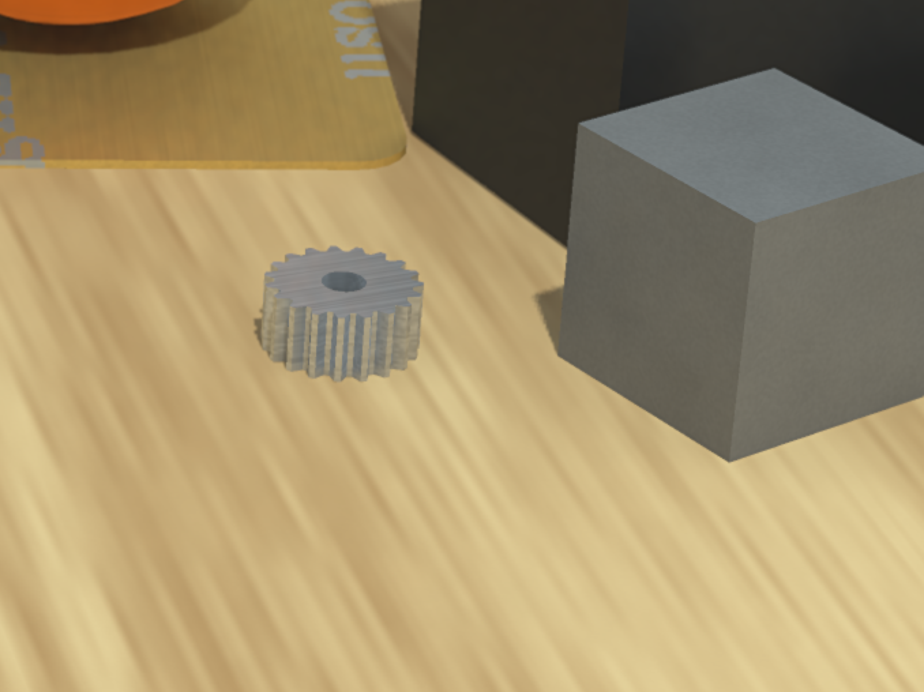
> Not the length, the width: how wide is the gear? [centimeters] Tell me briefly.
Maybe 2.4 cm.
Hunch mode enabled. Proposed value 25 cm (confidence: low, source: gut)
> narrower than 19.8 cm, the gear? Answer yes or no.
yes
